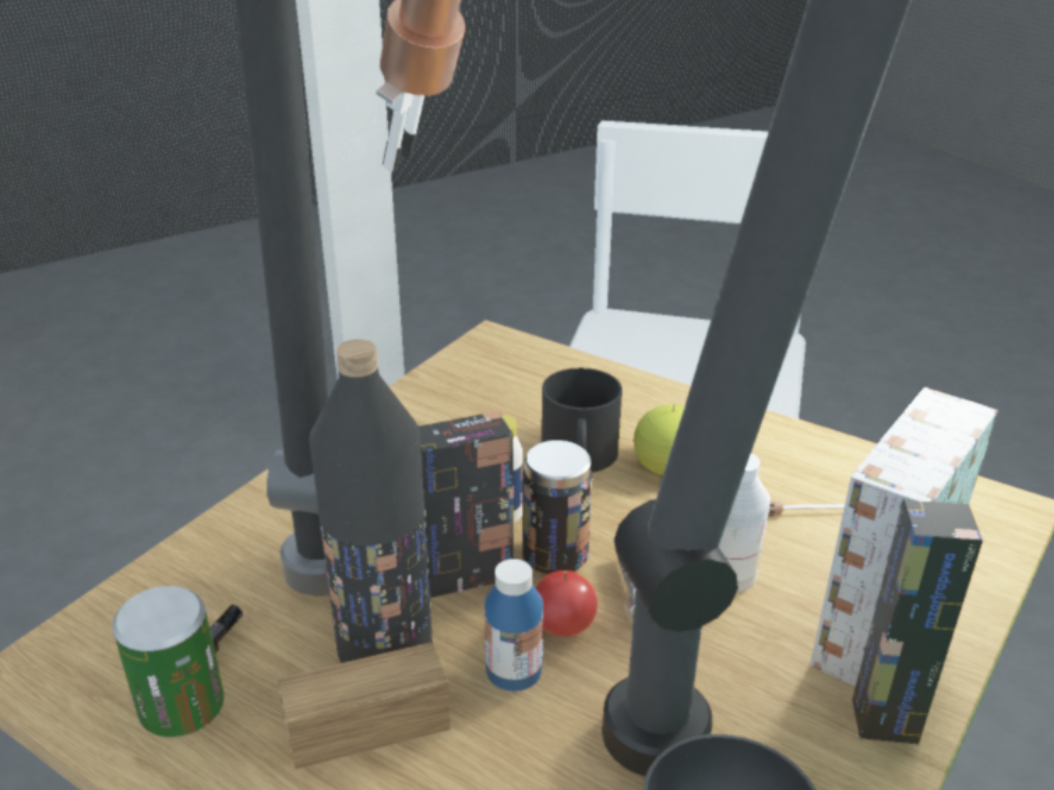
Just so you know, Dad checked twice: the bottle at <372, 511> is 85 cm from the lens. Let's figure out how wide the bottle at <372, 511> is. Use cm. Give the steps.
Distance = 85.0 cm (your figure)
Edges: (318, 504), (422, 491)
Span in pixels = √((422 − 318)² + (504 − 491)²) = 105 px
Focal length ≈ 1070 px
Physical span = distance × span in pixels ÷ focal length = 85.0 × 105 ÷ 1070 = 8.3 cm
